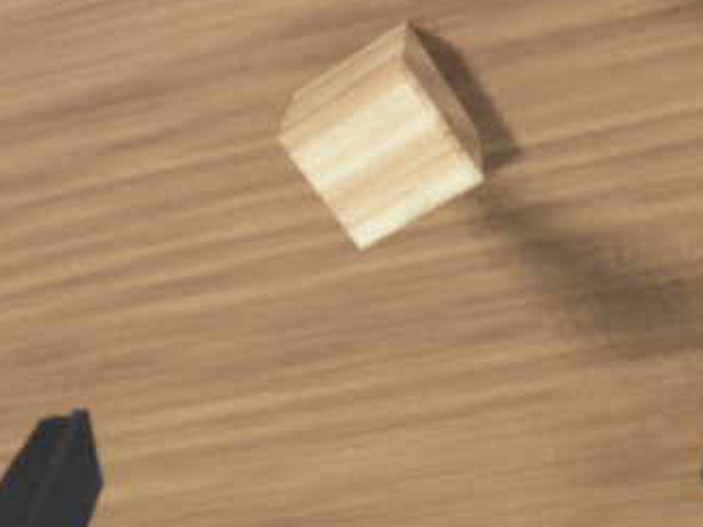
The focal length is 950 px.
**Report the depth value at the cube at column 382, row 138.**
17.6 cm

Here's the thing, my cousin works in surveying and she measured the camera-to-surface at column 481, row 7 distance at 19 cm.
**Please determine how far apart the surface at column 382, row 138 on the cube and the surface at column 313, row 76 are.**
3.2 cm

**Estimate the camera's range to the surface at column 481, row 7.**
19 cm

